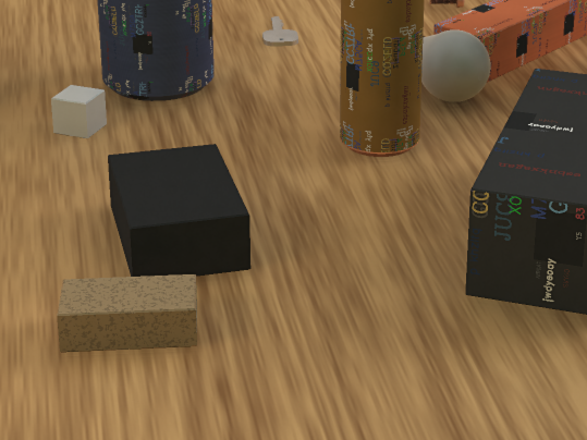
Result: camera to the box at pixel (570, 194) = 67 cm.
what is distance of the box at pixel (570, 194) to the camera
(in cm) 67 centimeters
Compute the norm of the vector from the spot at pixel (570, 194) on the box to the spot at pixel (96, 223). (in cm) About 25.4 centimeters
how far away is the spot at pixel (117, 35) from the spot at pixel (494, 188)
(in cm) About 32.2 centimeters
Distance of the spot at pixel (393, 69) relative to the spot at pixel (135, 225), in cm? About 19.6 centimeters
